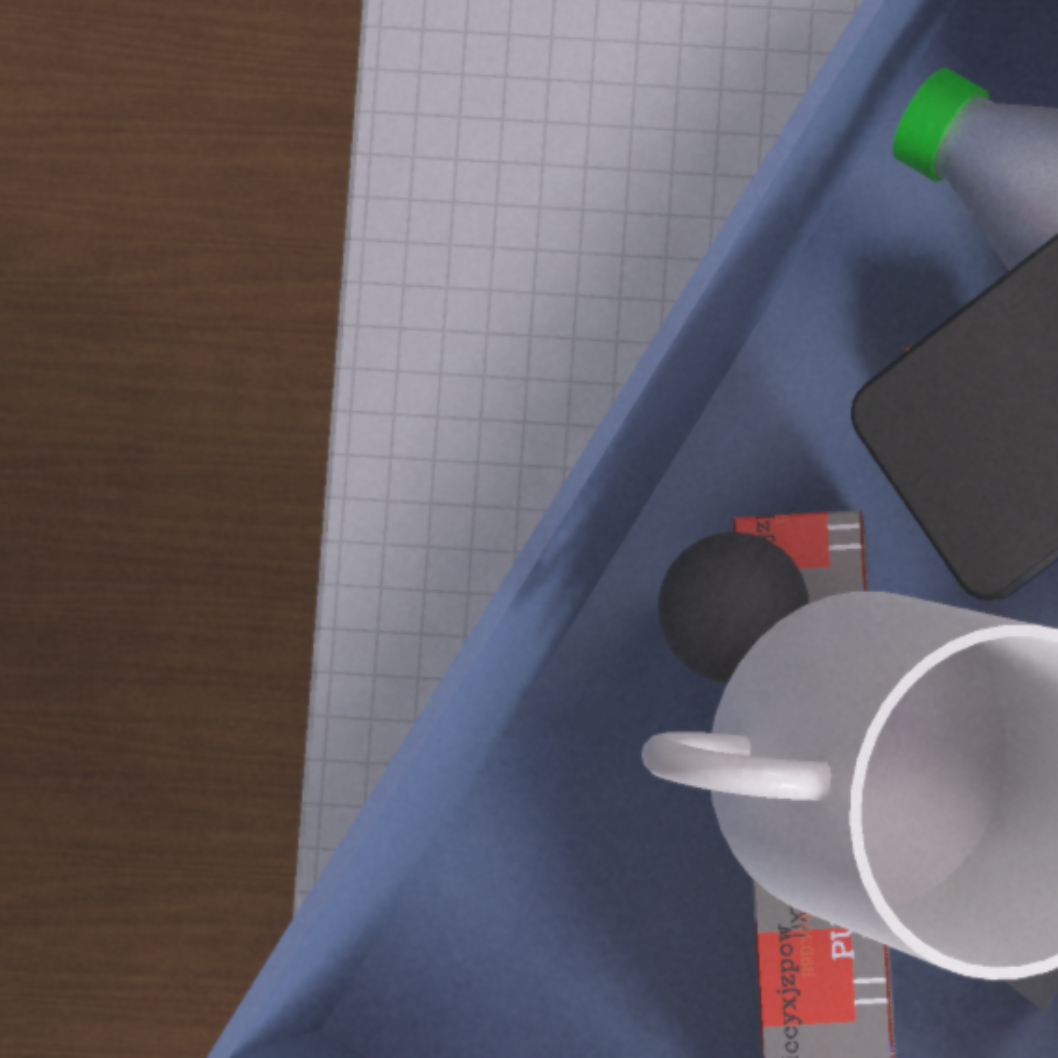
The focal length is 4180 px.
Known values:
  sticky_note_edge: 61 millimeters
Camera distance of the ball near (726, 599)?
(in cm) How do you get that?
Physical span ≈ 4.0 cm
Opposite edges: (672, 649), (776, 547)
Apparent span = sqrt((776 - 672)^2 + (649 - 547)^2) = 146 px
Depth = focal length * physical span / apparent span = 4180 * 4.0 / 146 = 114.5 cm
